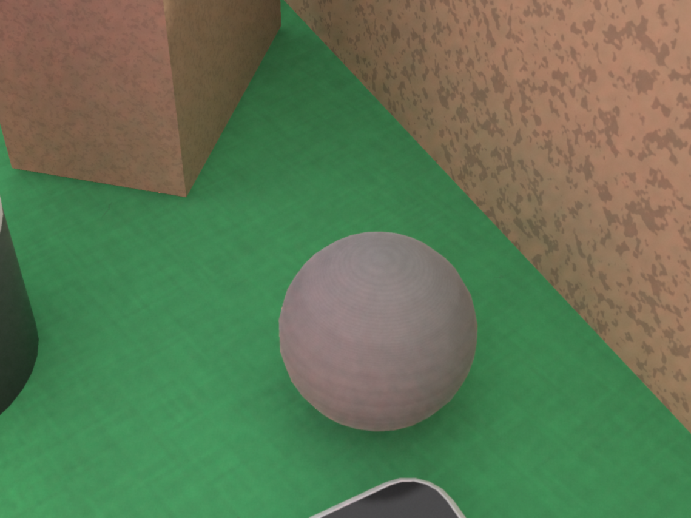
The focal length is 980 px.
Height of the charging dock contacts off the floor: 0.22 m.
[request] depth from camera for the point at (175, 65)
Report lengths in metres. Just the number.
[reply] 0.25
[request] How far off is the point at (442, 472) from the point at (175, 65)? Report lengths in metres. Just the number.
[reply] 0.122
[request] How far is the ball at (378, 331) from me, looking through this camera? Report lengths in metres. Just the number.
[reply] 0.191
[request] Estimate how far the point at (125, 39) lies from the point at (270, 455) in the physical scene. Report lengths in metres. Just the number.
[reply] 0.11
